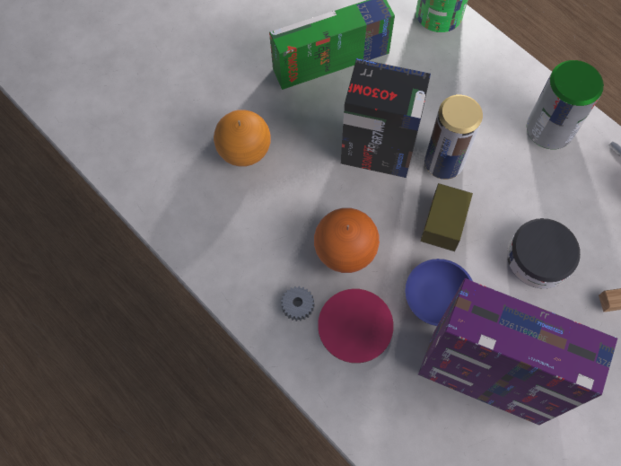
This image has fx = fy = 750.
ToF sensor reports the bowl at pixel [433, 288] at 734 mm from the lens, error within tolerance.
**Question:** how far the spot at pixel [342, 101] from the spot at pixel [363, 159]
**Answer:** 87 mm

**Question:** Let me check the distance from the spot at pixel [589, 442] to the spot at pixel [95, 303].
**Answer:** 889 mm

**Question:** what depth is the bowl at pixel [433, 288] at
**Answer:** 734 mm

